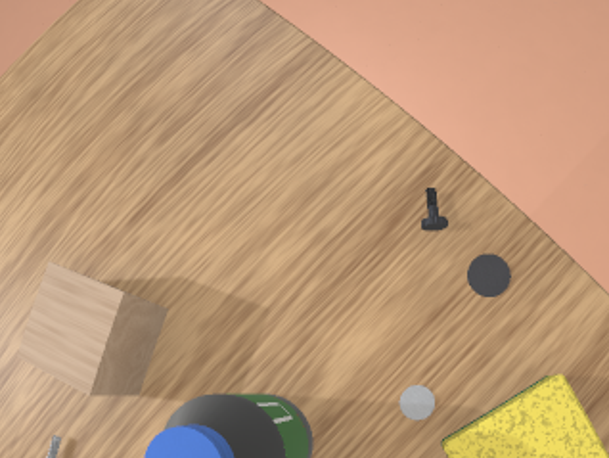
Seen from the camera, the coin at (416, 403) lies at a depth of 0.257 m.
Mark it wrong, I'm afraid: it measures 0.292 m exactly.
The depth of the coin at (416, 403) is 0.292 m.
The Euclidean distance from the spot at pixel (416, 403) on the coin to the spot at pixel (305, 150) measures 0.179 m.
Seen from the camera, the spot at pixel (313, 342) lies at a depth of 0.316 m.
